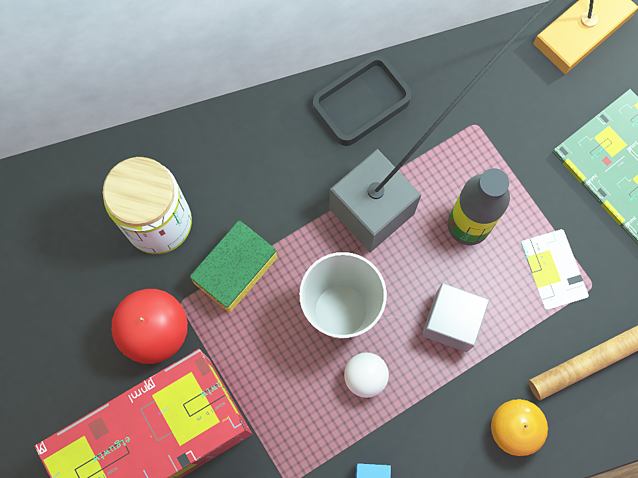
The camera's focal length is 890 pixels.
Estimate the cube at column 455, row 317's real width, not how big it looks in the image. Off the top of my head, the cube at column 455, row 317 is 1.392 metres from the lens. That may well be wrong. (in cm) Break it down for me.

Distance from the camera: about 97.5 cm
Edge pixels: (431, 309), (480, 326)
Size in pixels = sqrt((480 - 431)^2 + (326 - 309)^2) = 52 px
Actual size = distance from the camera * size in pixels / focal length = 97.5 * 52 / 890 = 5.7 cm
